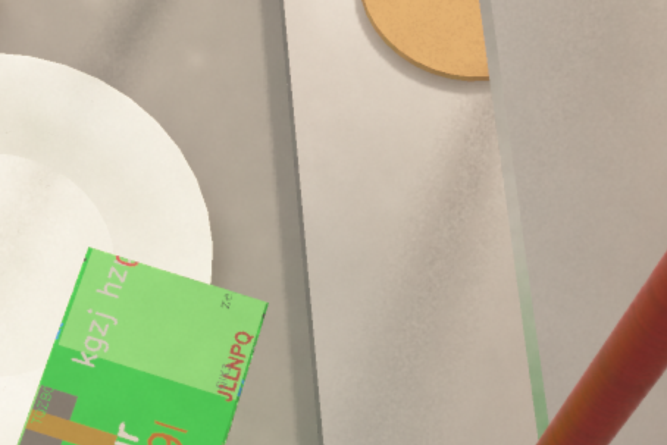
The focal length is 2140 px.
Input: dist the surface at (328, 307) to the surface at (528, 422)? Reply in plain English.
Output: Around 9.5 cm, point to point.
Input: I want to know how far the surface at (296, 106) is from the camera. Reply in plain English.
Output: 93.3 cm.
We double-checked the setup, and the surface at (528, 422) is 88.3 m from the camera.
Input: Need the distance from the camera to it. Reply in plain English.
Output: Roughly 88.3 cm. The 88.3 m figure must have the wrong number or unit.
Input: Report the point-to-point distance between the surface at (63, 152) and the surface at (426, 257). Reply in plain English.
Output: My estimate is 16.1 cm.
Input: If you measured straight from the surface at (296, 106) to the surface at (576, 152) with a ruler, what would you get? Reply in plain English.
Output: Close to 36.9 cm.
